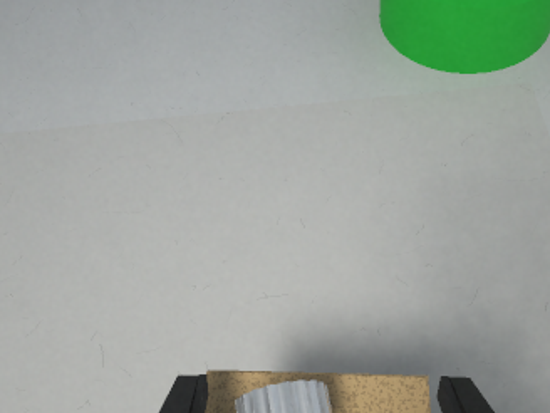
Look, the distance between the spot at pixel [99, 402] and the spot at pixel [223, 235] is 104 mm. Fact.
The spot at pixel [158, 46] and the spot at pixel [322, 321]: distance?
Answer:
240 mm
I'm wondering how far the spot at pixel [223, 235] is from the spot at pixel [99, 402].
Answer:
104 mm
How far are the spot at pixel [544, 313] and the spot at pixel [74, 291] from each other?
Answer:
241 mm
